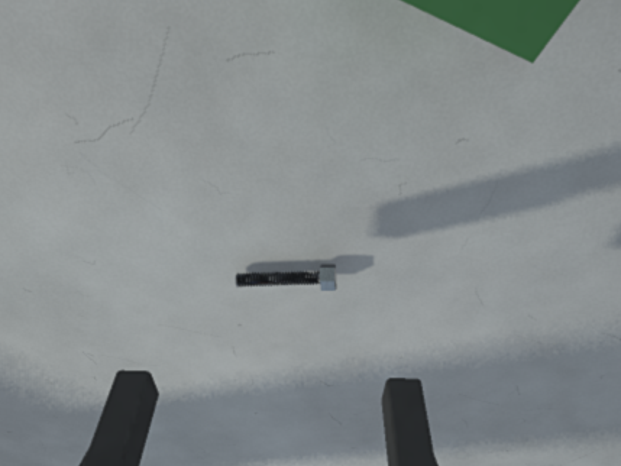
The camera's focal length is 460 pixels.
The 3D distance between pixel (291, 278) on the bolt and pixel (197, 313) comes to 4.5 cm.
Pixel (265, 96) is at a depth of 11.5 cm.
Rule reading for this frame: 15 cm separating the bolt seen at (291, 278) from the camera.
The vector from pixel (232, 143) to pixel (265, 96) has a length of 1.7 cm.
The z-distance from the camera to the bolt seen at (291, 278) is 15 cm.
